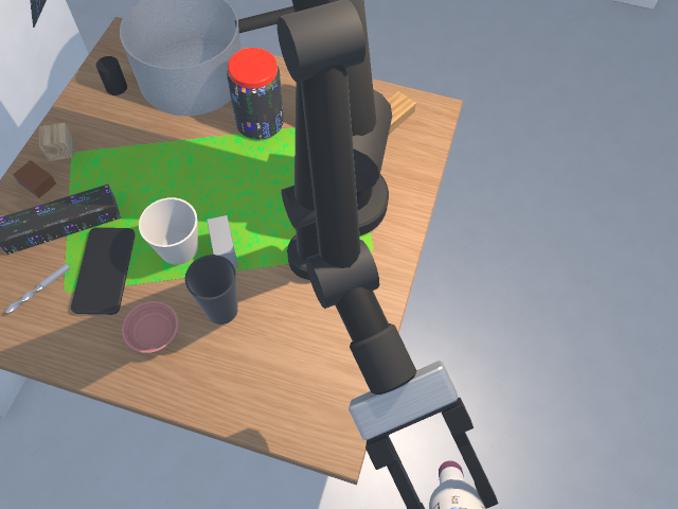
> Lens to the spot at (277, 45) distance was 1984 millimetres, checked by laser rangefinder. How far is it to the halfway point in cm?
99.2
